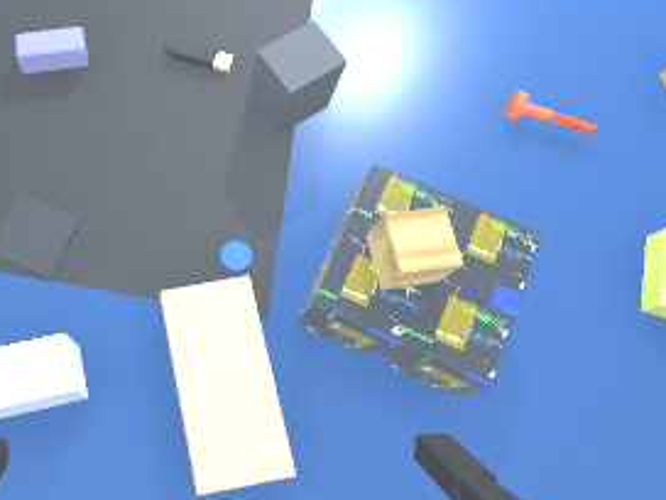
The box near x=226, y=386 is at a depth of 14 inches.
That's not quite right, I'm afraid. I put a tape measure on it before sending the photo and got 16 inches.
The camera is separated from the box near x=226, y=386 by 16 inches.
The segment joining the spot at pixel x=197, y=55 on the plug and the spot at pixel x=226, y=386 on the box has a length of 11 inches.
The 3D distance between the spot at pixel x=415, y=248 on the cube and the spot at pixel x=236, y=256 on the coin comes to 5 inches.
